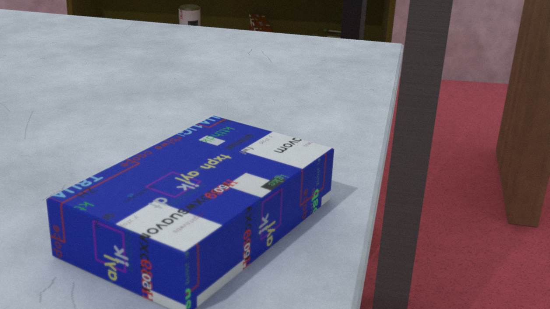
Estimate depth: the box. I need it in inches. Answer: 11.2 in from the camera.
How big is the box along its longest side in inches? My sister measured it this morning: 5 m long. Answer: 5 m can't be right. It looks like about 5 in.
